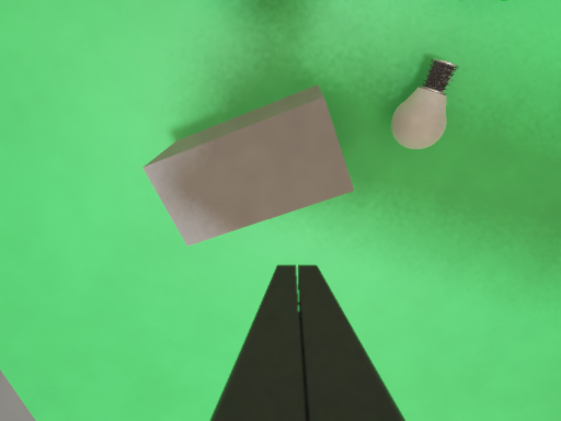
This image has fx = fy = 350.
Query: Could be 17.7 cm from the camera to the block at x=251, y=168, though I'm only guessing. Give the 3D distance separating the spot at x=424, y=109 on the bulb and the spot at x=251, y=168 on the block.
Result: The distance is about 7.5 cm.
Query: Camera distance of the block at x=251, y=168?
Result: About 13.5 cm from the camera.
